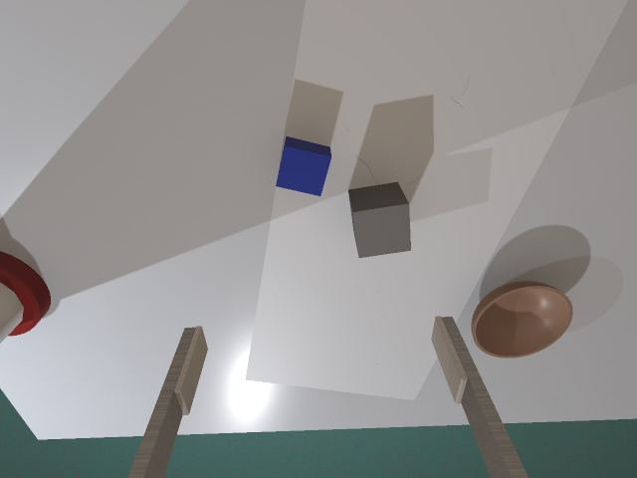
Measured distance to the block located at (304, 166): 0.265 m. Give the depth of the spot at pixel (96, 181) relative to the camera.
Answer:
about 0.294 m
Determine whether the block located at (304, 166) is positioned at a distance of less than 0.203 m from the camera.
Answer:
nope
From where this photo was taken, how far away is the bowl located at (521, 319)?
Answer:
about 0.372 m
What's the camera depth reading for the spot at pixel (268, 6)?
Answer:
about 0.235 m
